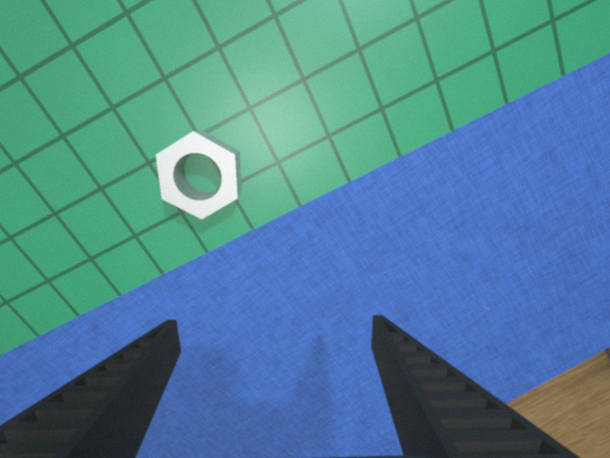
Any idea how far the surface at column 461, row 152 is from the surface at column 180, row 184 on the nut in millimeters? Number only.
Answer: 159
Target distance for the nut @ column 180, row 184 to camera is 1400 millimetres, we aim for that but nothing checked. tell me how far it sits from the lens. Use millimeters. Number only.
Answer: 170
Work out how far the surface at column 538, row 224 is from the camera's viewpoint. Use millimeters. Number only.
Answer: 207
